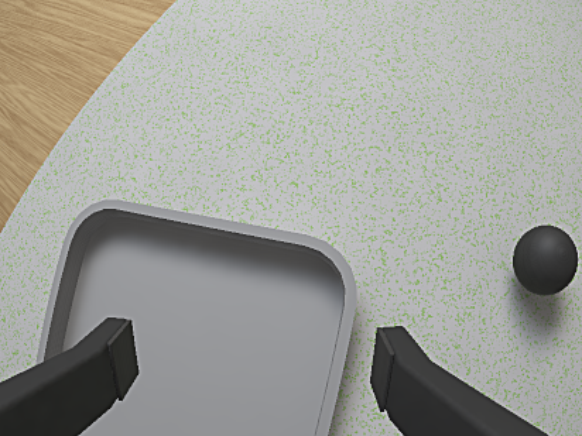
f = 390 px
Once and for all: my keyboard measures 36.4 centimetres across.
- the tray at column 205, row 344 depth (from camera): 26.6 centimetres
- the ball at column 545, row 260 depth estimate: 21.9 centimetres
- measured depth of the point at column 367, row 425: 24.3 centimetres
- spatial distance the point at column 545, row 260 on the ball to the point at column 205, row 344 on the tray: 24.3 centimetres
